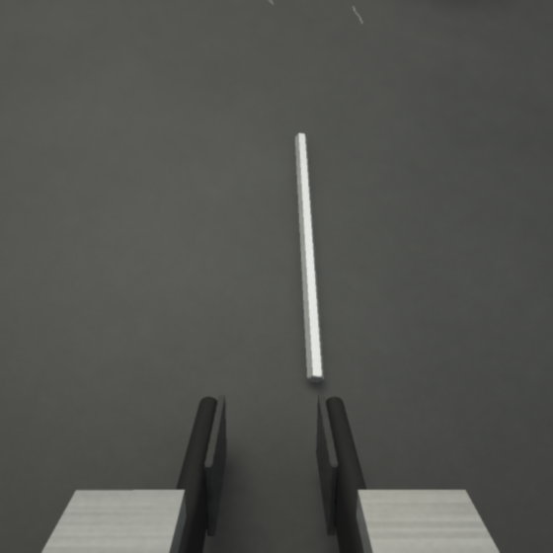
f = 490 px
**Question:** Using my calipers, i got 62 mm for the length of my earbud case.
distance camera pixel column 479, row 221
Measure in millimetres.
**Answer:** 152 mm

